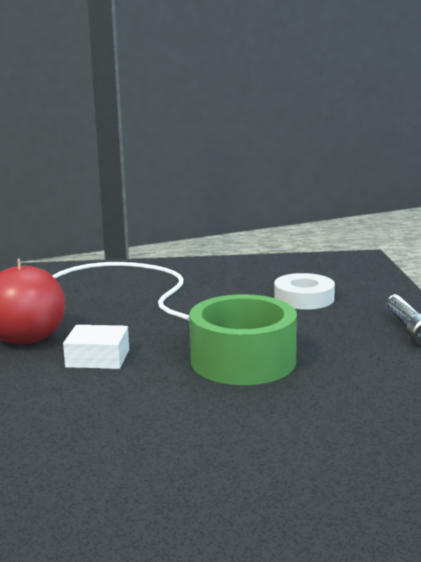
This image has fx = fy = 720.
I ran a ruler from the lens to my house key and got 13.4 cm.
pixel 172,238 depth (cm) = 368.7
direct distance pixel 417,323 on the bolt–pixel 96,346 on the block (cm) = 30.2
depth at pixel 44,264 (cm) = 97.5
